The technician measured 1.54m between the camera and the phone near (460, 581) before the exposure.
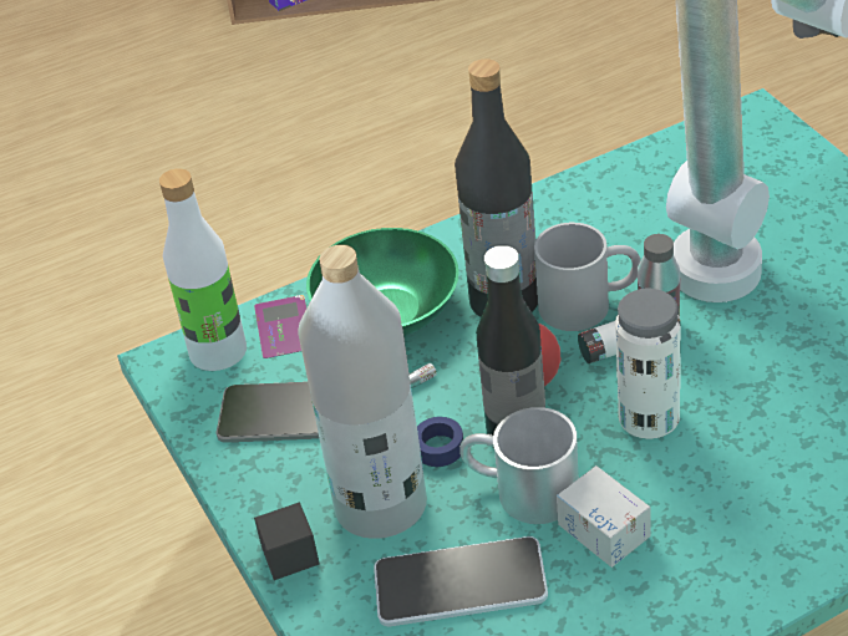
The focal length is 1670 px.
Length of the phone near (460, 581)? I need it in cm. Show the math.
Distance from the camera = 154.0 cm (from the question)
Edge pixels: (377, 593), (543, 568)
Size in the image = √((543 - 377)² + (593 - 568)²) = 168 px
Physical size = distance from the camera × size in the image / focal length = 154.0 × 168 / 1670 = 15.5 cm
